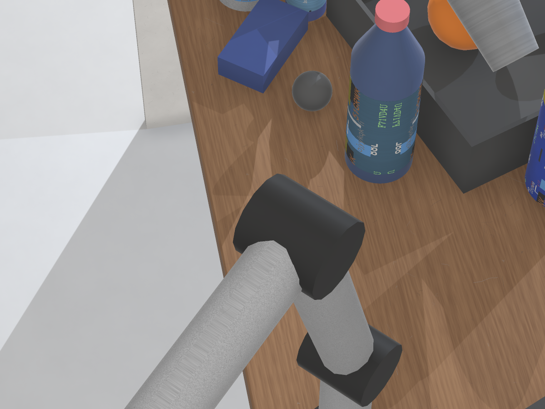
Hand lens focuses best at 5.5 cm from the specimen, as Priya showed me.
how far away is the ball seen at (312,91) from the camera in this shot 154.6 cm
